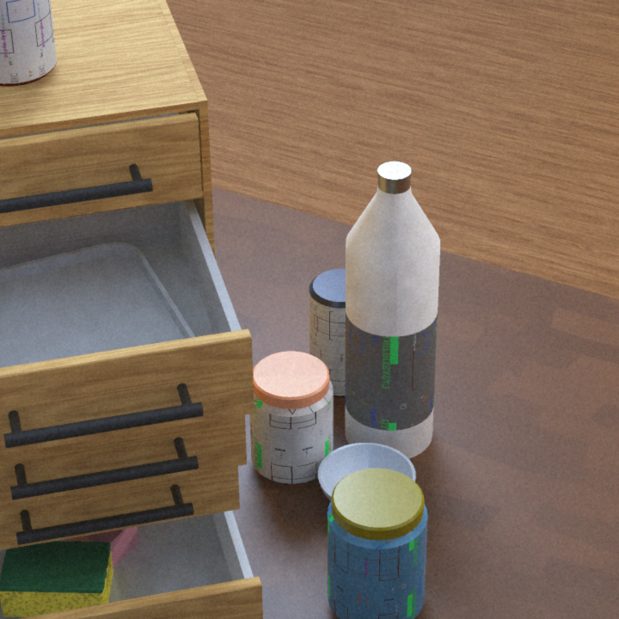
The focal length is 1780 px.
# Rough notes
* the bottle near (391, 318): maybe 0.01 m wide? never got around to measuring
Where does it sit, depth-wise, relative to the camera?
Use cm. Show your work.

True size ≈ 8.6 cm
Opposite edges: (345, 310), (436, 310)
Apparent size = 436 − 345 = 91 px
Depth = focal length × true size / apparent size = 1780 × 8.6 / 91 = 168.2 cm
